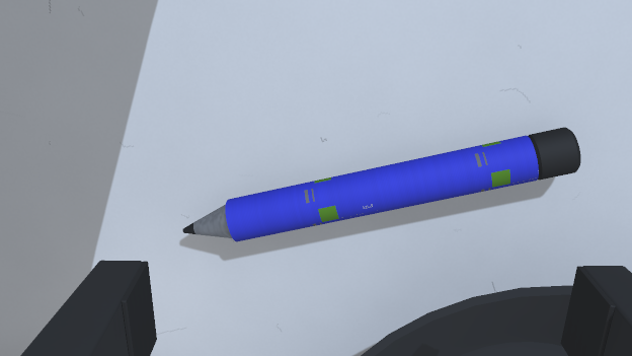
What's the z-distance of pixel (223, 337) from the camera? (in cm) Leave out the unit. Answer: 20
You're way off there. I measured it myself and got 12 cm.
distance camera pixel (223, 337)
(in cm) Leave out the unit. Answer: 12
